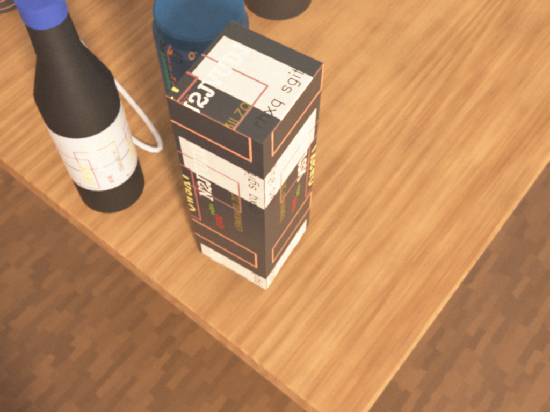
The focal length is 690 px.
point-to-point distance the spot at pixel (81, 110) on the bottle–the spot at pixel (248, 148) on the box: 154 millimetres
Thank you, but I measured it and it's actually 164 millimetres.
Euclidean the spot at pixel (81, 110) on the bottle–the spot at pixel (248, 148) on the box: 164 millimetres
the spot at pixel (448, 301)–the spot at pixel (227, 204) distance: 1157 millimetres
